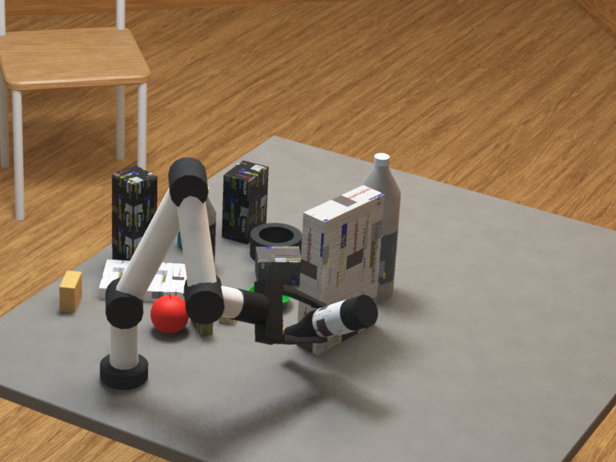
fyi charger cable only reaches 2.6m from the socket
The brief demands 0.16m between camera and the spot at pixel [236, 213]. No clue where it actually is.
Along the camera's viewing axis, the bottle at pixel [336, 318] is 3.38m out.
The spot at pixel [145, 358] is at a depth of 3.46m.
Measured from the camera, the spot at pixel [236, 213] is 3.95m away.
